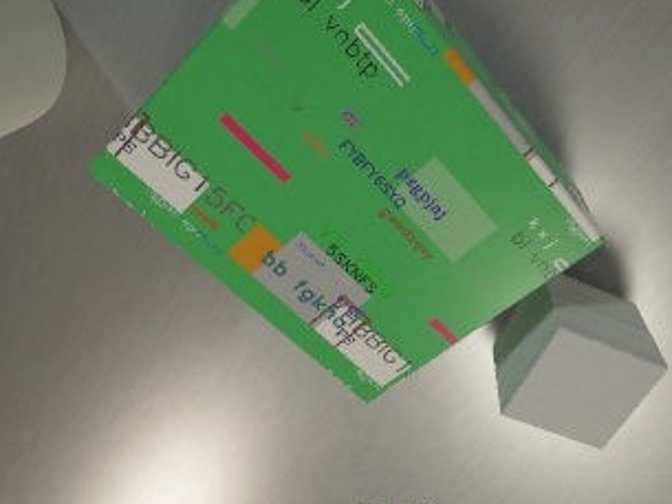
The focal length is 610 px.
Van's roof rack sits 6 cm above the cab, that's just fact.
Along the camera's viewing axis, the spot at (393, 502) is 29.6 cm out.
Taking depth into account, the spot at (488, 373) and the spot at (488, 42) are 13.3 cm apart.
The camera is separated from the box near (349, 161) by 16.7 cm.
